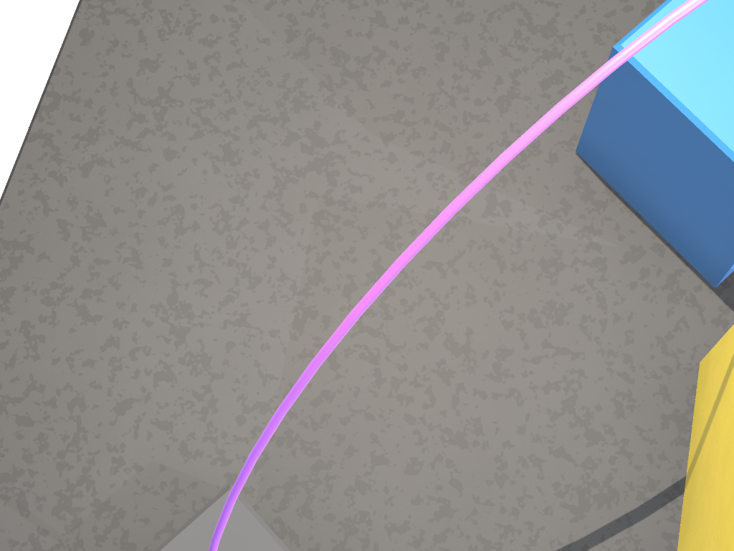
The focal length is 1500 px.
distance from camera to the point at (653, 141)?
61.4 cm
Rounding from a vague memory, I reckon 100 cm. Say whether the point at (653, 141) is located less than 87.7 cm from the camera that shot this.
Yes
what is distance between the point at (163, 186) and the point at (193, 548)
17.1 cm
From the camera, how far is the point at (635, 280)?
67.2 cm
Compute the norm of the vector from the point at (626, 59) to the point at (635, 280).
26.9 cm
